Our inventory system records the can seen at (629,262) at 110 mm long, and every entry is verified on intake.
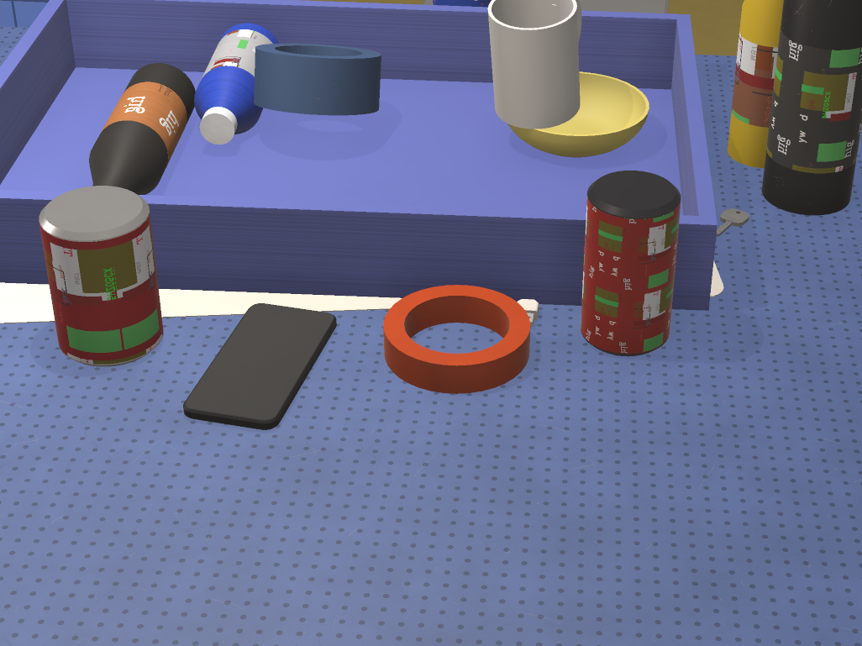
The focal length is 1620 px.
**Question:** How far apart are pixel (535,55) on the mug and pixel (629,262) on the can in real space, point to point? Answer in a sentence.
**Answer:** It comes to 236 mm.

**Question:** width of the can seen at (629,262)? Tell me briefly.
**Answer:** 53 mm wide.

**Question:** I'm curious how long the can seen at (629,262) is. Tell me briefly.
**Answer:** 110 mm end to end.

